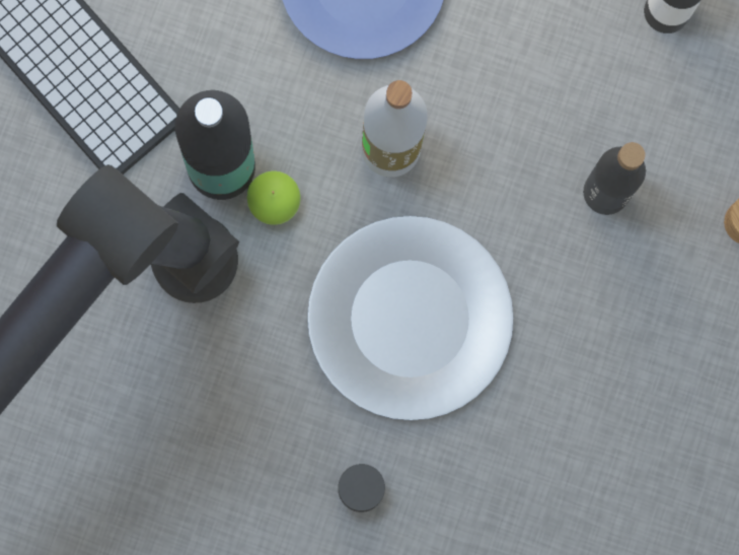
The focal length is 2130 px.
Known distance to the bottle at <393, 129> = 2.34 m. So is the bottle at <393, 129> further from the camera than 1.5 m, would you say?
Yes.

